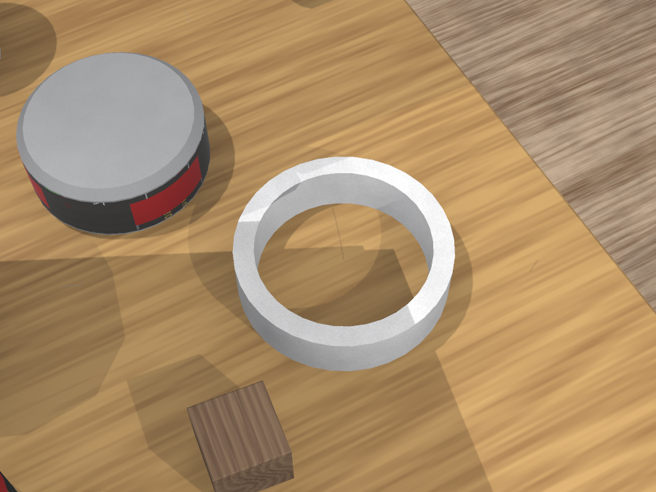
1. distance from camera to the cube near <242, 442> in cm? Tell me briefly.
Its depth is about 37.9 centimetres.
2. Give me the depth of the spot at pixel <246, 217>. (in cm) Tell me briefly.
43.9 centimetres, roughly.
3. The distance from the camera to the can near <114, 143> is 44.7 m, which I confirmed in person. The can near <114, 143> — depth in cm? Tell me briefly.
44.7 m can't be right. It looks like about 44.7 centimetres.
